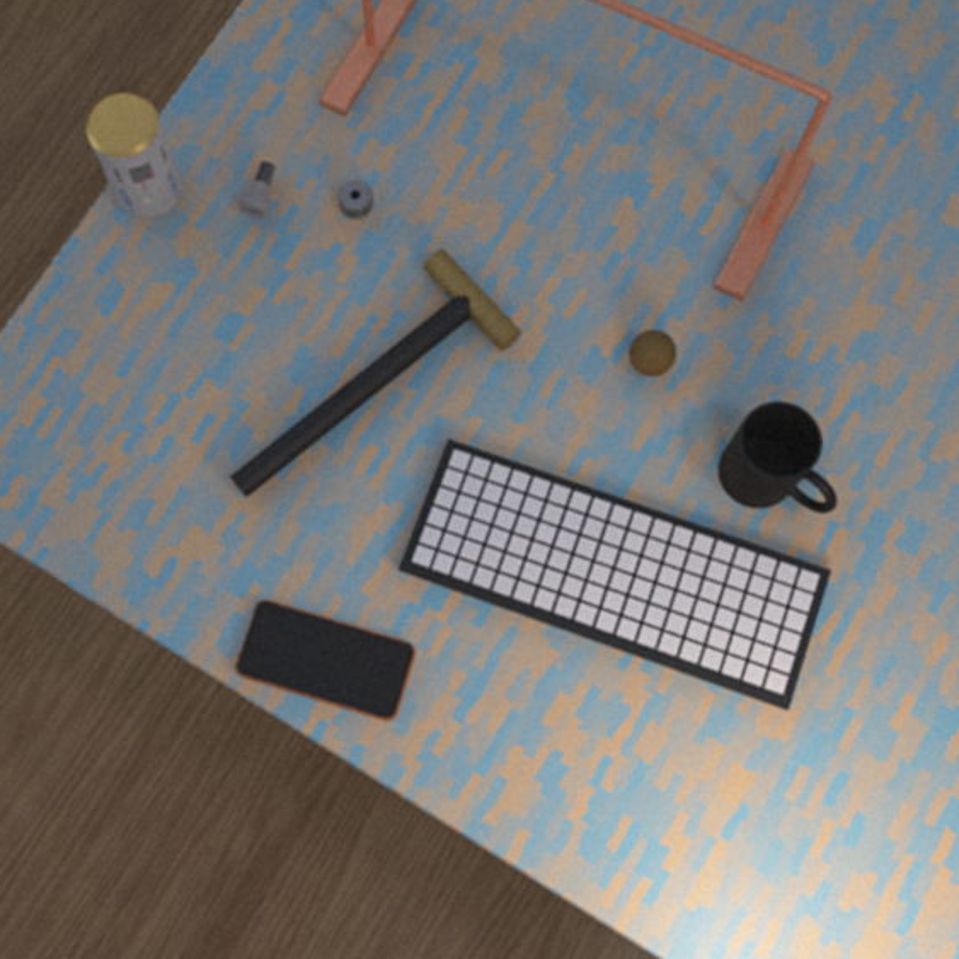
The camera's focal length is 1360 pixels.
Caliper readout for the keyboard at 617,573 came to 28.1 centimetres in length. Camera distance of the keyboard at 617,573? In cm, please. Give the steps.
Physical span = 28.1 cm (from the question)
Opposite edges: (423, 507), (808, 639)
Apparent span = sqrt((808 - 423)**2 + (639 - 507)**2) = 407 px
Depth = focal length * physical span / apparent span = 1360 * 28.1 / 407 = 93.9 cm
